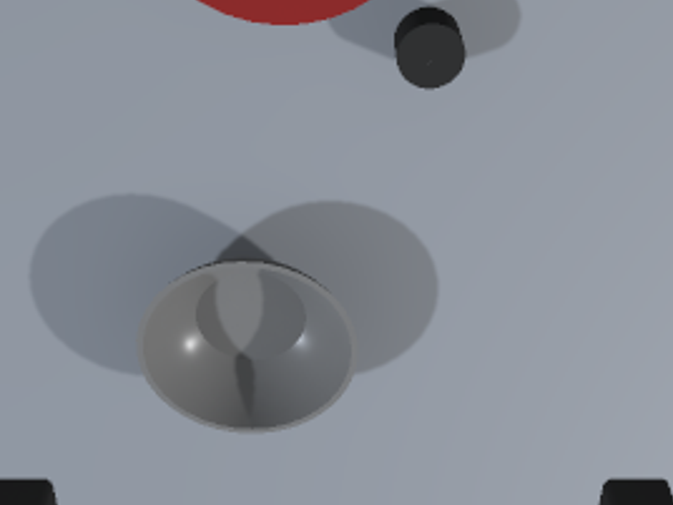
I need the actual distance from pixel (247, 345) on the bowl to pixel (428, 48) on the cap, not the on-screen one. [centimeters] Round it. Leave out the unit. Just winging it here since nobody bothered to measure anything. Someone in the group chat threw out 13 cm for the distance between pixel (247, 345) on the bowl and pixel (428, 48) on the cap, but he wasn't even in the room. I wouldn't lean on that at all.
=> 17
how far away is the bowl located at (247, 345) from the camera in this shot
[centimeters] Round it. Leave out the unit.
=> 49
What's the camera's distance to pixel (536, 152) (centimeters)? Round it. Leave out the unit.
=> 44
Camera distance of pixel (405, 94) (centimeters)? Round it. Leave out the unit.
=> 42
